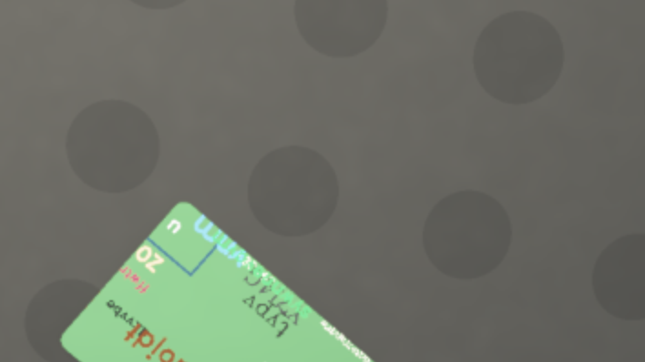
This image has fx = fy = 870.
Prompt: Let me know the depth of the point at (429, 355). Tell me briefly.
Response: Measured from the camera, the point at (429, 355) is 25.5 centimetres away.

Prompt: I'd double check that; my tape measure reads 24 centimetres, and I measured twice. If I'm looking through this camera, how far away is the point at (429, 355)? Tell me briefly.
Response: The camera is separated from the point at (429, 355) by 24 centimetres.

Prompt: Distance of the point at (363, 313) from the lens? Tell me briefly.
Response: The distance between the lens and the point at (363, 313) is 23.6 centimetres.

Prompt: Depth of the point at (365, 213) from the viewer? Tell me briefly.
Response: Measured from the camera, the point at (365, 213) is 23.4 centimetres away.

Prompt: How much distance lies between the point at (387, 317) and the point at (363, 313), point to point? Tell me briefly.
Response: The Euclidean distance from the point at (387, 317) to the point at (363, 313) measures 0.7 centimetres.

